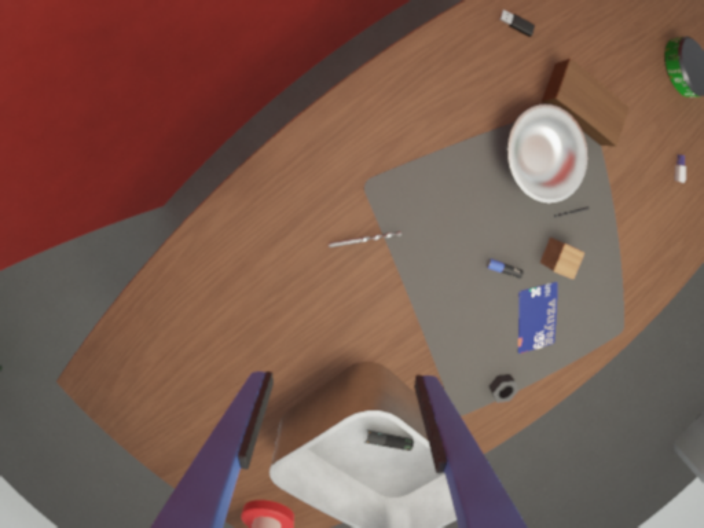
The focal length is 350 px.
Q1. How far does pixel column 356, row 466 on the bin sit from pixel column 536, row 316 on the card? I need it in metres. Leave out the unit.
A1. 0.317

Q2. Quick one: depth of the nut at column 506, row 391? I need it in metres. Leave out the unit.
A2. 0.399

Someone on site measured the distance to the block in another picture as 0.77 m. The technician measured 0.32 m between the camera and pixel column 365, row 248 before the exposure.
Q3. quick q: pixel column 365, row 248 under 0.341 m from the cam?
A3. yes

